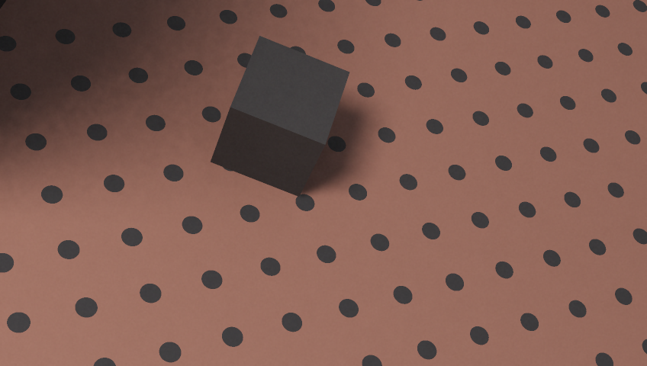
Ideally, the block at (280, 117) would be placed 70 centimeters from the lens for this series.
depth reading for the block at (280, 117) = 56.4 centimeters
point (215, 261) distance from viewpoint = 56.9 centimeters
